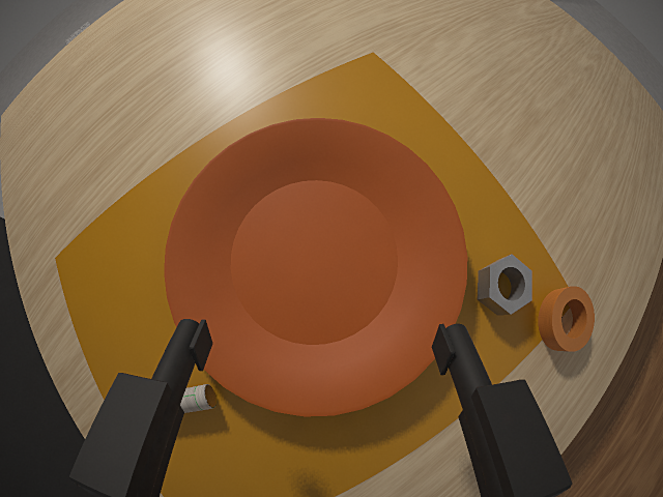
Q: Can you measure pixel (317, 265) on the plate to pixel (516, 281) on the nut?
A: 15.3 centimeters.
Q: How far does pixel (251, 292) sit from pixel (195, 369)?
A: 7.5 centimeters.
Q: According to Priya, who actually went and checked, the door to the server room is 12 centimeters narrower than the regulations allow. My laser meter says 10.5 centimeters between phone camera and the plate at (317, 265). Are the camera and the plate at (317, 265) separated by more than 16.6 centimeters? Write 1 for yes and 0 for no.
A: 0
